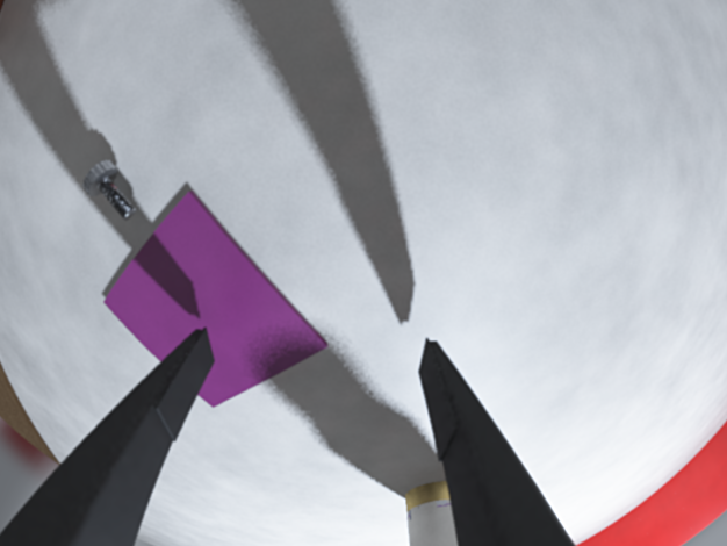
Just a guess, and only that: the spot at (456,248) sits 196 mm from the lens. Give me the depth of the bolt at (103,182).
Approximately 78 mm
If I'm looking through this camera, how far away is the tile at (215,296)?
Approximately 106 mm
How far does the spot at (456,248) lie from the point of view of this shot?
Approximately 103 mm
